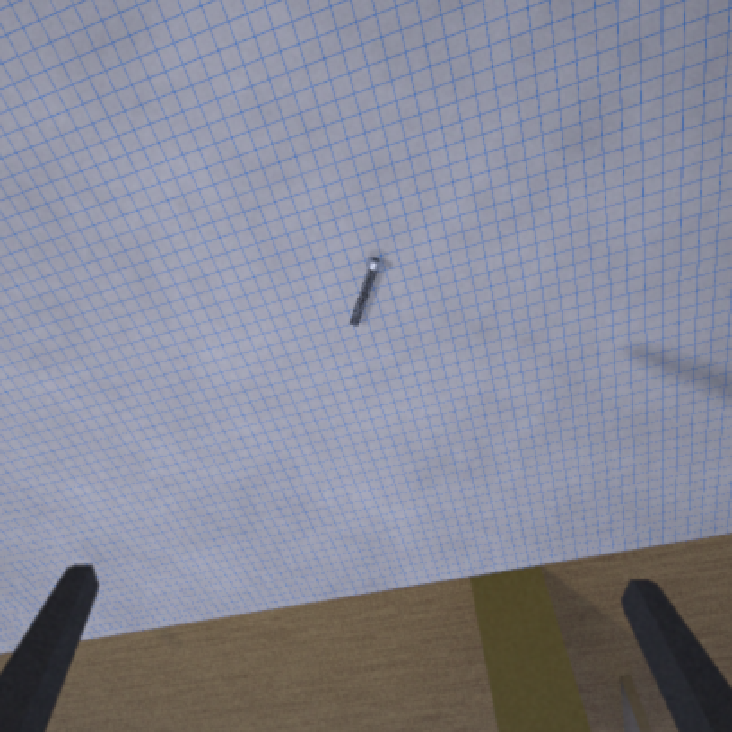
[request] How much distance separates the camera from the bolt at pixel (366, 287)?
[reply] about 332 millimeters
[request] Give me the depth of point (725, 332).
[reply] about 360 millimeters
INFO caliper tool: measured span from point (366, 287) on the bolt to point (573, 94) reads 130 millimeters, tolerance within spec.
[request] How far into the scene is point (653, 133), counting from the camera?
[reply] about 291 millimeters
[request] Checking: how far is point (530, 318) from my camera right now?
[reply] about 342 millimeters
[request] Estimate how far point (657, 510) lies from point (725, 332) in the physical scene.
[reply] about 144 millimeters
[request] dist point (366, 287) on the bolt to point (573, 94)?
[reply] 130 millimeters
